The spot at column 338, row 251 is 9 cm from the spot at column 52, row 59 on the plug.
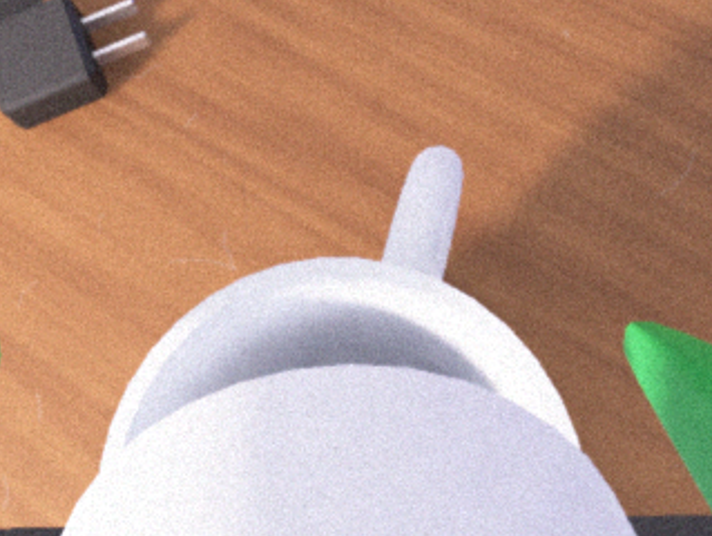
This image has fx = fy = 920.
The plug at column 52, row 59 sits 23 cm from the camera.
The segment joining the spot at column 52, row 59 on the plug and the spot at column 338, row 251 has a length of 9 cm.
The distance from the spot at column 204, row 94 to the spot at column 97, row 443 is 9 cm.
